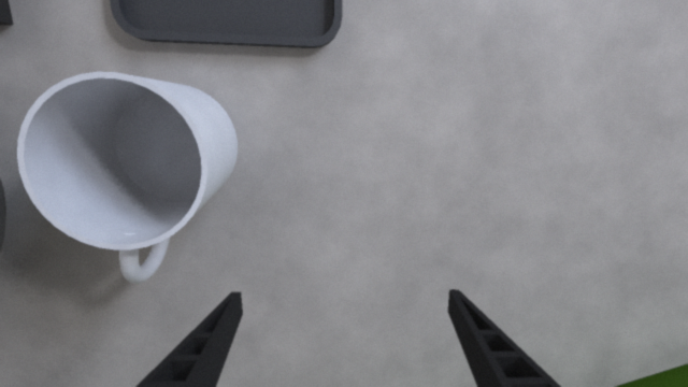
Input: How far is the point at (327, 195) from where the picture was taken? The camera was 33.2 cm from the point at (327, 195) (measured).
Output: 33.2 cm.
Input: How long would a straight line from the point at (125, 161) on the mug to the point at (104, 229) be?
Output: It comes to 9.2 cm.
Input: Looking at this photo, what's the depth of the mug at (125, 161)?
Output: Depth: 30.6 cm.
